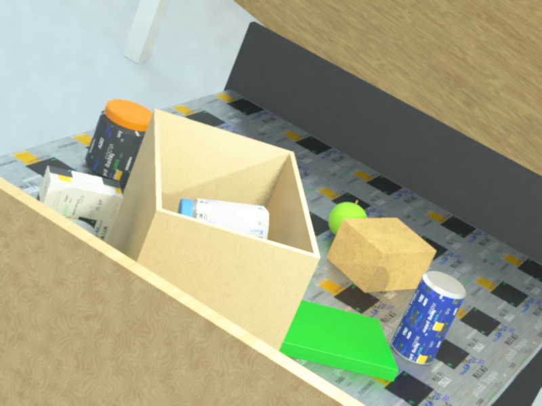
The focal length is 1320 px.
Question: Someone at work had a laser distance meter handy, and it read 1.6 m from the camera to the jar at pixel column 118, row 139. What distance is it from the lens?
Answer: 1.6 m from the camera.

